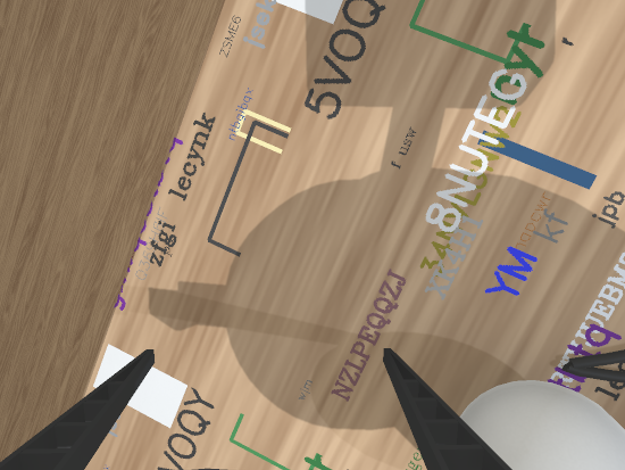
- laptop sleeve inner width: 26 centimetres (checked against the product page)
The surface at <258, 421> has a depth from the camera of 19 centimetres.
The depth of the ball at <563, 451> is 12.1 centimetres.
